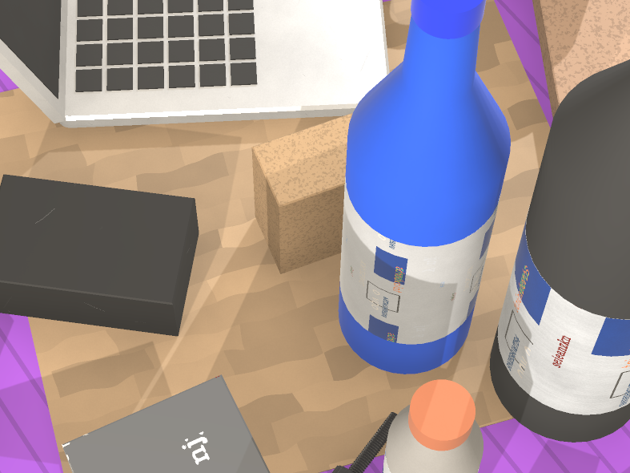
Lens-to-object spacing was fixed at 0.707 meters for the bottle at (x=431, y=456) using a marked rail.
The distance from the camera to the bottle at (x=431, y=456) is 0.707 meters.
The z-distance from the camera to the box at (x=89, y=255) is 0.841 meters.
